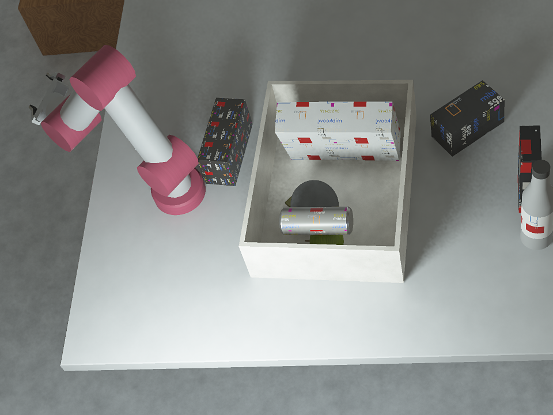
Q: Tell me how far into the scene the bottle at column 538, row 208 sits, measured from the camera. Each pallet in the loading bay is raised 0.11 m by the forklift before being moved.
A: 1.85 m.
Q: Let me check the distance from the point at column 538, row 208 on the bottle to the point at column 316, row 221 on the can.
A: 0.4 m.
